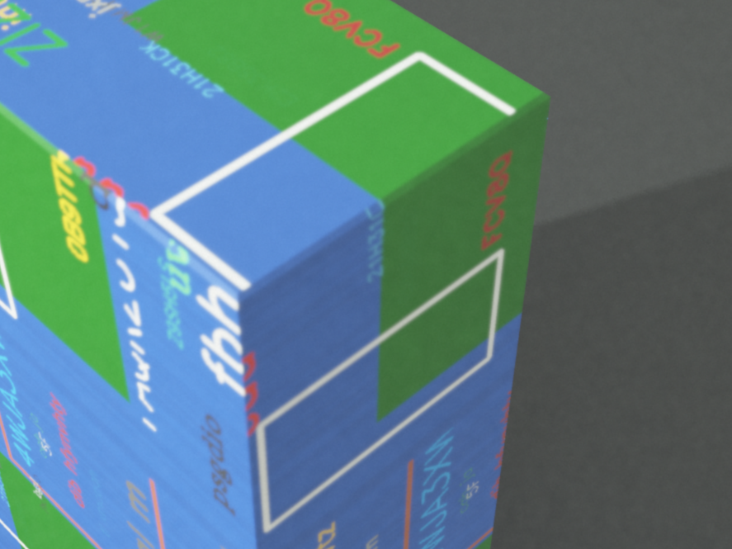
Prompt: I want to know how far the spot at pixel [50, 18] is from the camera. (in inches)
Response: 8.5

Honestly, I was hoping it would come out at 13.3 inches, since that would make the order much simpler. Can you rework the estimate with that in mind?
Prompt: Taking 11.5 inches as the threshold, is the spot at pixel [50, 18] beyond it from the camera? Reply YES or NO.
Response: NO.

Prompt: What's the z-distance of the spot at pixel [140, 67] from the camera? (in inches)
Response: 8.1

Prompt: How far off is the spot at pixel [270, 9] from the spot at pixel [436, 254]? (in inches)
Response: 1.8

